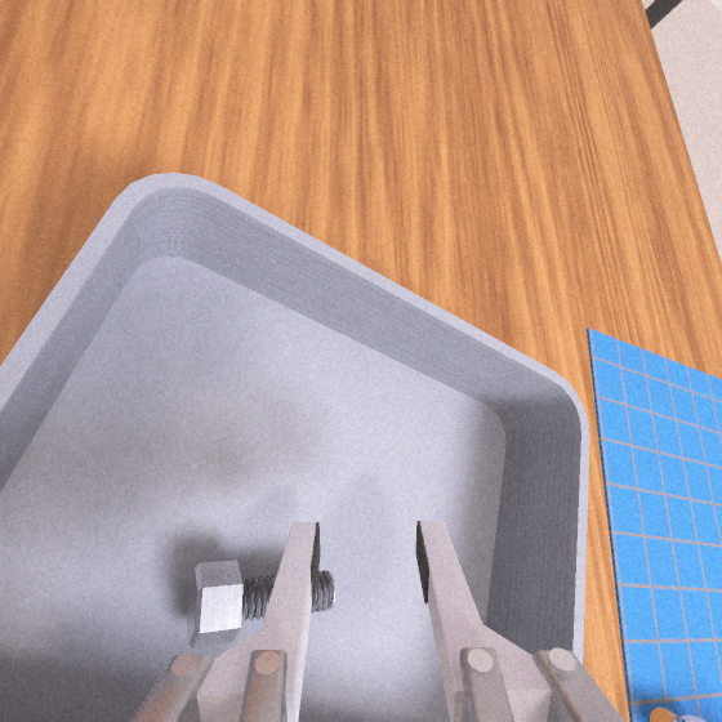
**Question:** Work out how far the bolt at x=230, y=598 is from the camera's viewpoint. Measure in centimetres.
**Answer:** 12.3 cm

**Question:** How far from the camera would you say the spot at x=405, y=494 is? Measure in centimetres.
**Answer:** 17.8 cm

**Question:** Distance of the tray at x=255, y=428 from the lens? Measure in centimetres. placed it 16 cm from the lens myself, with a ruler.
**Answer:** 16 cm

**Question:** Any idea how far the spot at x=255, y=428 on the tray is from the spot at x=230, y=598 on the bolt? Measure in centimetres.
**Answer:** 5.5 cm

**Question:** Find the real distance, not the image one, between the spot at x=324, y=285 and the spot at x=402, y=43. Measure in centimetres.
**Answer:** 20.5 cm

